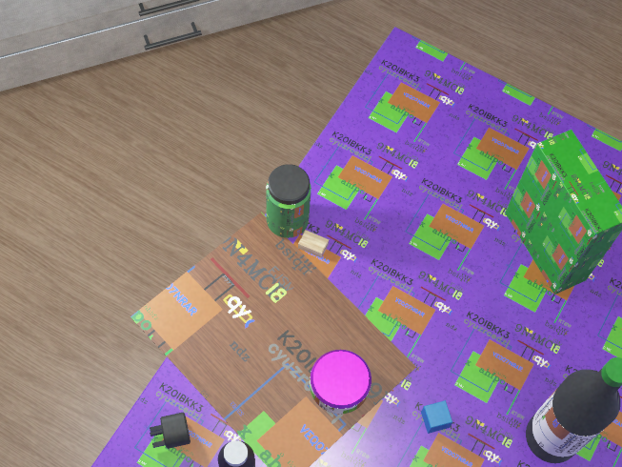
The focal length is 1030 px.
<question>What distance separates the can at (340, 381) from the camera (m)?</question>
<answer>1.42 m</answer>
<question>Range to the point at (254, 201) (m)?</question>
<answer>2.33 m</answer>
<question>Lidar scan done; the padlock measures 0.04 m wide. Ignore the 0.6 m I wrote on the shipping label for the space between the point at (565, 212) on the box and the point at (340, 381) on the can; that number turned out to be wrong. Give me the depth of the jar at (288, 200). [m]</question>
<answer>1.44 m</answer>
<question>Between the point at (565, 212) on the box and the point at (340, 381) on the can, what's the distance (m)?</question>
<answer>0.38 m</answer>
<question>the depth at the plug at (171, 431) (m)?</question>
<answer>1.37 m</answer>
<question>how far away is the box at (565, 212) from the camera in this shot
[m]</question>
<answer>1.39 m</answer>
